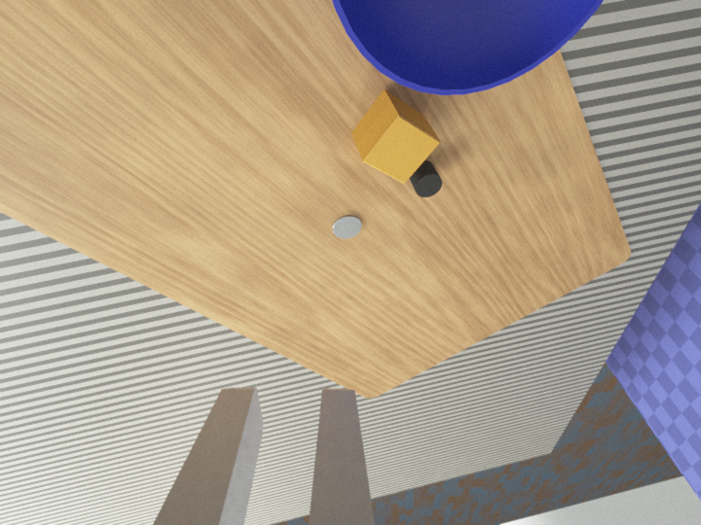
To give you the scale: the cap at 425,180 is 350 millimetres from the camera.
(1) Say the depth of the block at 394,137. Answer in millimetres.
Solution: 296 millimetres
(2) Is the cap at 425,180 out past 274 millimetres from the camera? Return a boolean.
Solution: True
